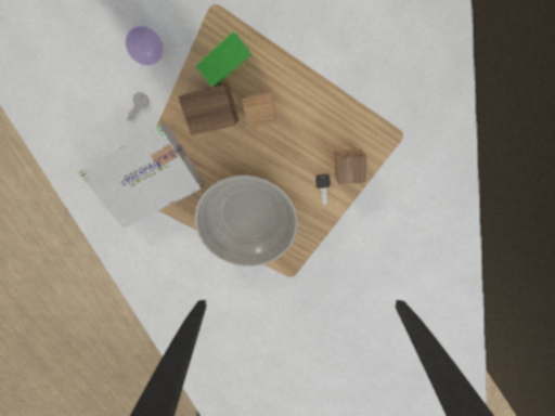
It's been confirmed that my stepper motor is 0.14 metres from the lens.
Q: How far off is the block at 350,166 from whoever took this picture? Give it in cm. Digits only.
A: 38.7
